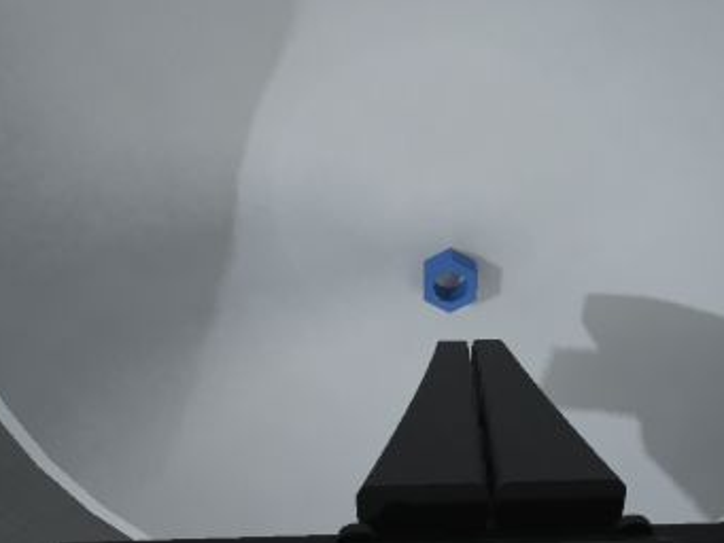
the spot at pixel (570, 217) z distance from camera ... 16.3 cm
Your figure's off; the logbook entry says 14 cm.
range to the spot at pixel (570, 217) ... 14 cm
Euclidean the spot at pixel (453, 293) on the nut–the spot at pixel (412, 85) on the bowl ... 4.5 cm
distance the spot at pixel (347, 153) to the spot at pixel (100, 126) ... 4.3 cm
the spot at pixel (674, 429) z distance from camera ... 14.1 cm
